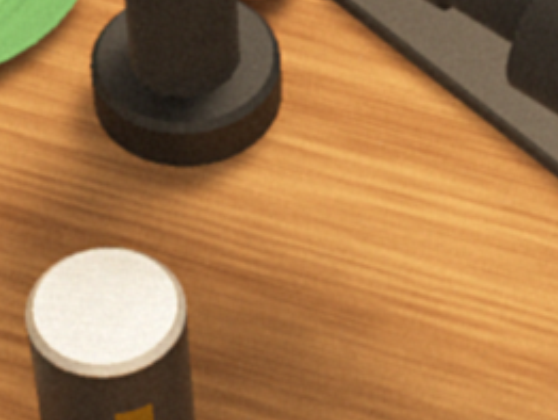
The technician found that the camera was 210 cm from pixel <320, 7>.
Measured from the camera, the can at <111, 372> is 175 cm away.
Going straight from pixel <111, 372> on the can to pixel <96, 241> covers 24 cm.
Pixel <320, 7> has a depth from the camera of 210 cm.
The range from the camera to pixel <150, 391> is 178 cm.
